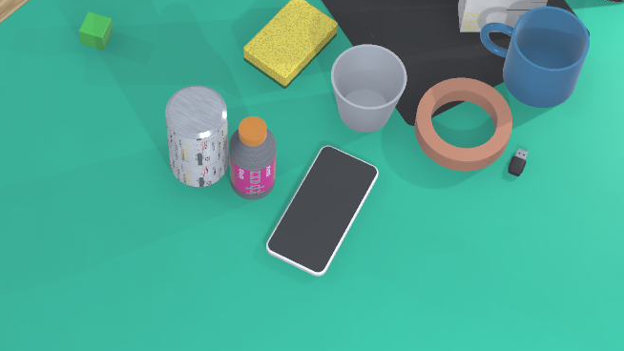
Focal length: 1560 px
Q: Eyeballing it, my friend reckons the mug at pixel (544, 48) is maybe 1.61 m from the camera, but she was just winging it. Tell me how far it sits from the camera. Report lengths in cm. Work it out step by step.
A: True size ≈ 10.3 cm
Edges: (503, 70), (589, 42)
Apparent size = √((589 − 503)² + (70 − 42)²) = 90 px
Depth = focal length × true size ÷ apparent size = 1560 × 10.3 ÷ 90 = 178.5 cm
